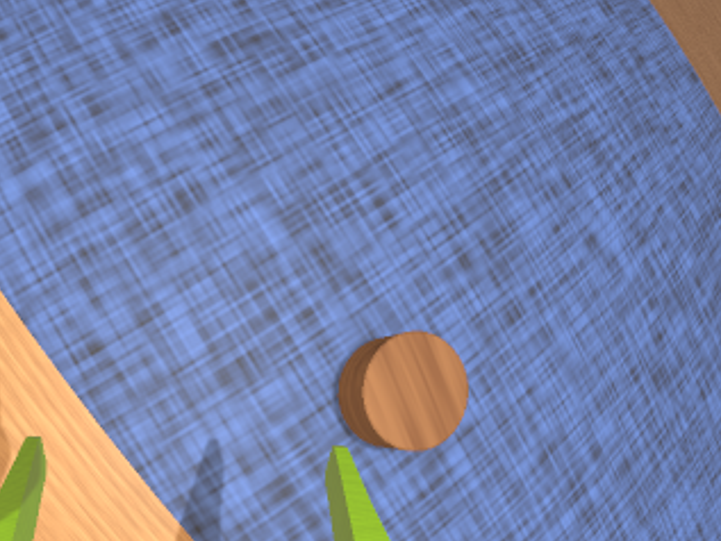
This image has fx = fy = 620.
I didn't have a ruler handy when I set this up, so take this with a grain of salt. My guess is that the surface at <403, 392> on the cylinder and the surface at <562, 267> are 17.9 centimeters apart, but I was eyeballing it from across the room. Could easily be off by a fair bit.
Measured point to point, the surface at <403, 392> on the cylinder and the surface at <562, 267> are 11 centimeters apart.
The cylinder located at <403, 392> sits 20.2 centimeters from the camera.
